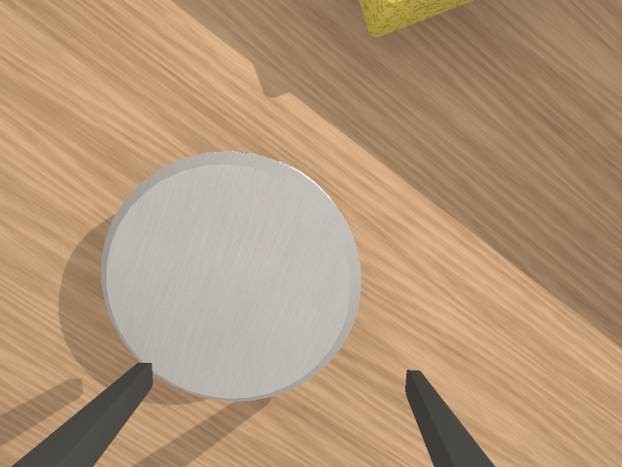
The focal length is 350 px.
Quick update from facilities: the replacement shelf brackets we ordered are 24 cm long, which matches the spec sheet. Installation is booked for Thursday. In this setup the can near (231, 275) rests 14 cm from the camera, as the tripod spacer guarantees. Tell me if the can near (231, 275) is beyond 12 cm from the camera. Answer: yep
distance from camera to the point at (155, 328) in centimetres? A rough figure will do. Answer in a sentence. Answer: It's 14 cm away.
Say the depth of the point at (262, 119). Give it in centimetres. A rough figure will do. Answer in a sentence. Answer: The camera is 17 cm from the point at (262, 119).
